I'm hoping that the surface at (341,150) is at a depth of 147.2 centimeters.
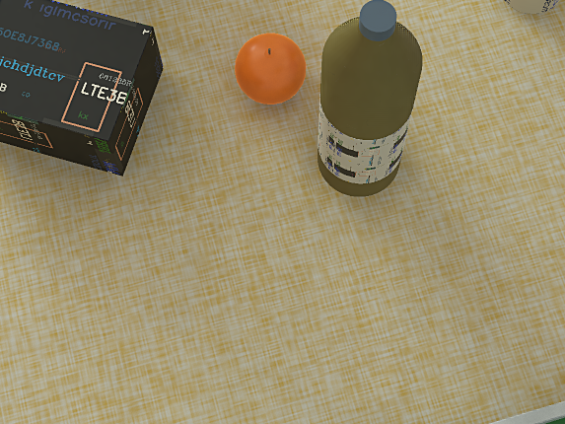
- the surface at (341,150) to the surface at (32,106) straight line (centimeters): 31.2
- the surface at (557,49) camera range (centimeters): 123.2
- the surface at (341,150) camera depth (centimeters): 107.3
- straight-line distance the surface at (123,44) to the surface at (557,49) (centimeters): 47.6
